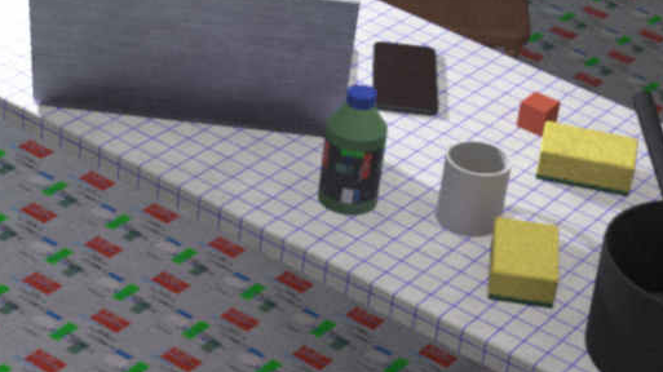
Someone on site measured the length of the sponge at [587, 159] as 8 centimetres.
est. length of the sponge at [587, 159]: 8 centimetres
